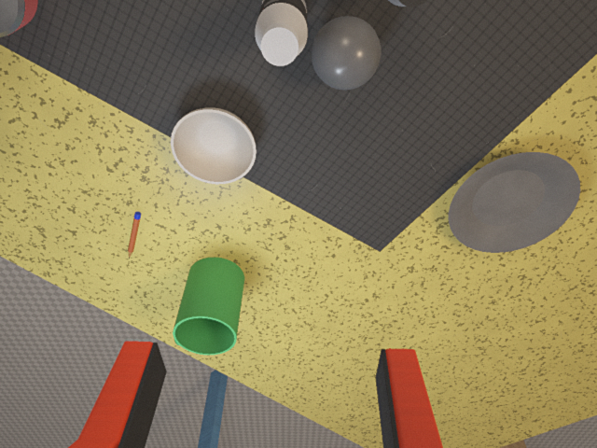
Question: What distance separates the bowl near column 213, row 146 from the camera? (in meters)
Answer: approx. 0.529 metres

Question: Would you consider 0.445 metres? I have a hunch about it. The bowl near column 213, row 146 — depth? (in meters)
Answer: approx. 0.529 metres

